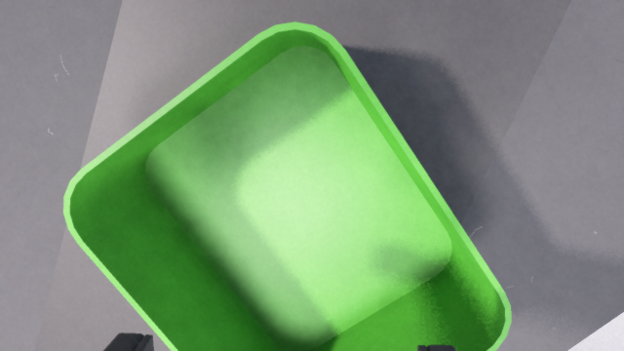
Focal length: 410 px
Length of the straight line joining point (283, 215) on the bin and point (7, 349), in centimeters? About 20.6 centimetres.
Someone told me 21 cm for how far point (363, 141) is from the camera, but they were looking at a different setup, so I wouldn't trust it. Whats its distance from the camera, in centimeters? About 22.7 centimetres.
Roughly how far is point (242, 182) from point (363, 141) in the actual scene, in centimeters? About 7.3 centimetres.
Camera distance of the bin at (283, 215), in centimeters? About 23.8 centimetres.
